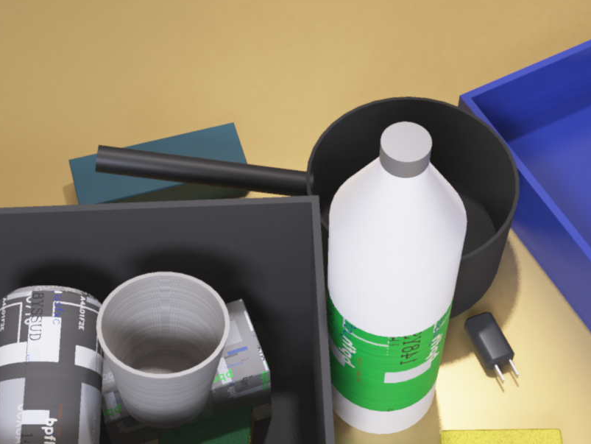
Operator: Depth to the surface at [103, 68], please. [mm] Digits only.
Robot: 1160
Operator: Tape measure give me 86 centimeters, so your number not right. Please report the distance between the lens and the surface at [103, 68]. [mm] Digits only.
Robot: 860
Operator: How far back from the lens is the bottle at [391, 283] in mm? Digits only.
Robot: 562
